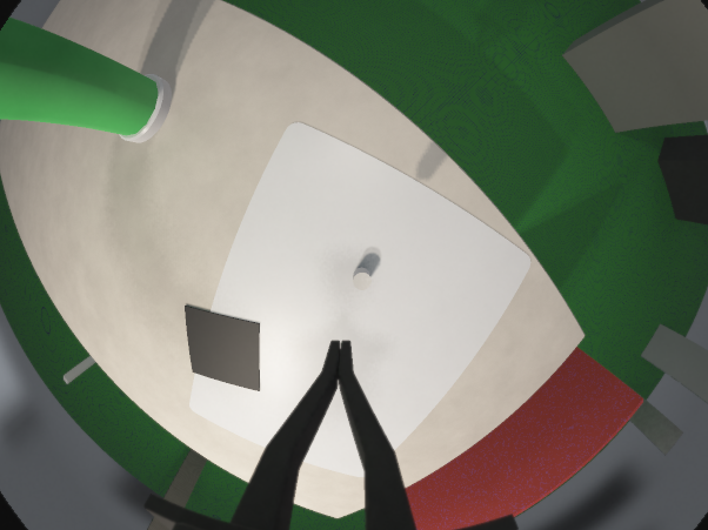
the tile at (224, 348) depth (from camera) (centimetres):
29.6
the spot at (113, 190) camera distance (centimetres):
25.1
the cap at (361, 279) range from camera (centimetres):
25.6
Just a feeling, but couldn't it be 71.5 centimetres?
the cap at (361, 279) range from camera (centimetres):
25.6
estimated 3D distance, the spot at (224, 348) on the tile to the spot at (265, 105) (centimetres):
28.8
